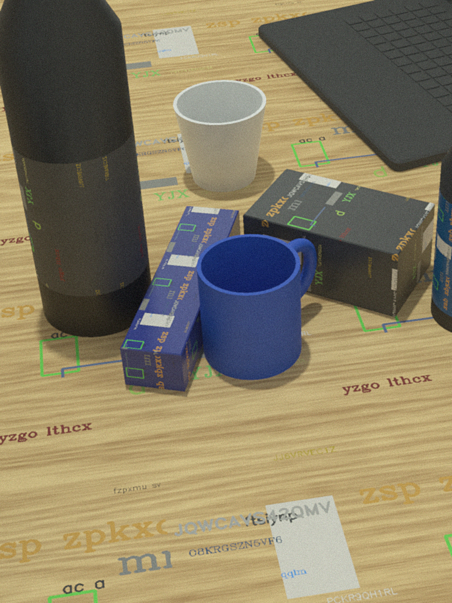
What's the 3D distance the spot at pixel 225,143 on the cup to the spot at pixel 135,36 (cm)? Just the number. 36.6
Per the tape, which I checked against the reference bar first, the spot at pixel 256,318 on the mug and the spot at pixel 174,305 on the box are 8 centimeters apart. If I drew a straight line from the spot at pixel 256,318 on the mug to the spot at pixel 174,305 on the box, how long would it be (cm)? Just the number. 8
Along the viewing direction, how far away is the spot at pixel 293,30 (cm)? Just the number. 128.3
